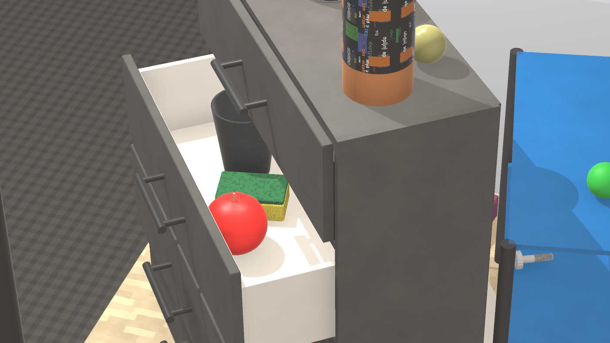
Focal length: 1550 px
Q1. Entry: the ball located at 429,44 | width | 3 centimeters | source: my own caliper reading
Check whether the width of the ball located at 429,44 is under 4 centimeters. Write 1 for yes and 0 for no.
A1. 1

